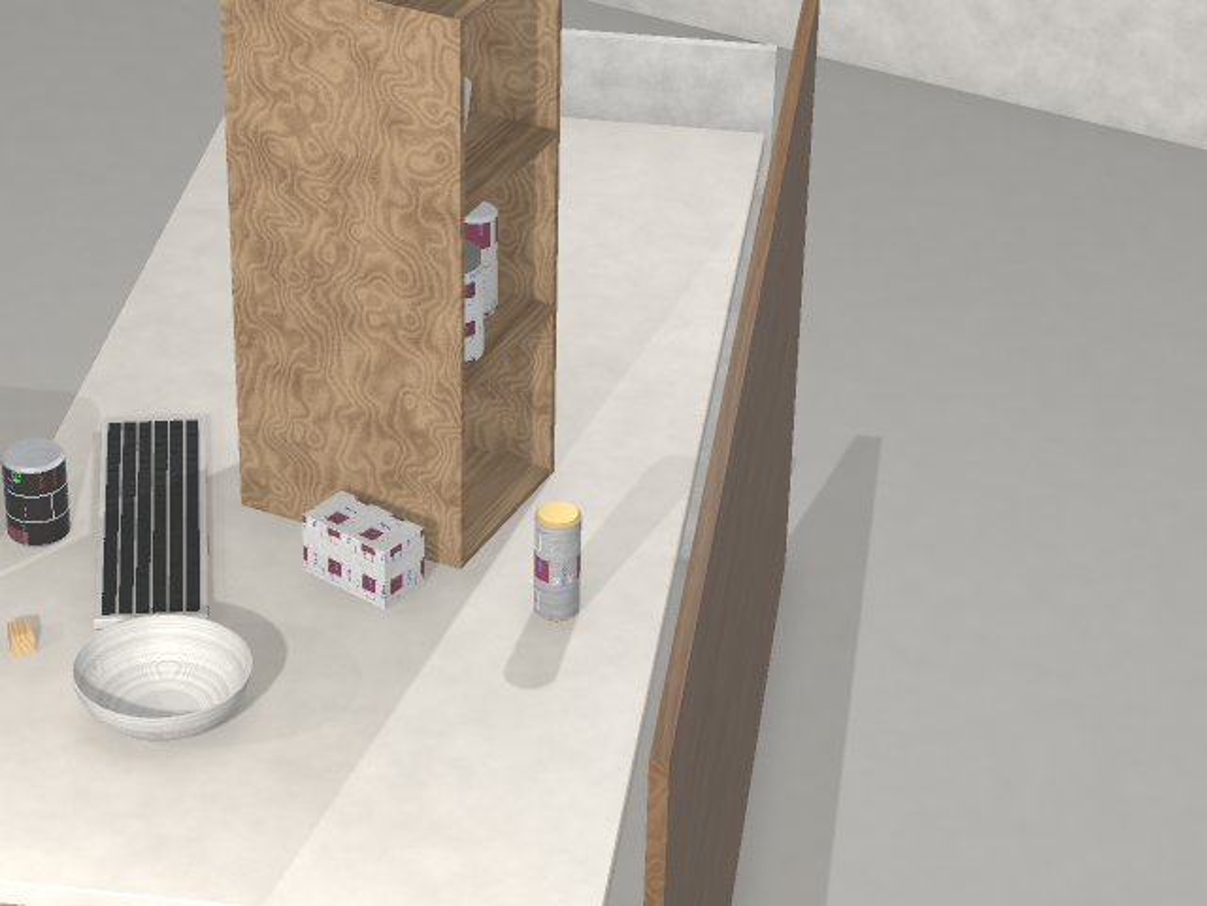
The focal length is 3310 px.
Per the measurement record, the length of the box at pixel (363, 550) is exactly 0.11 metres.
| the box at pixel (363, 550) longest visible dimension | 0.11 metres |
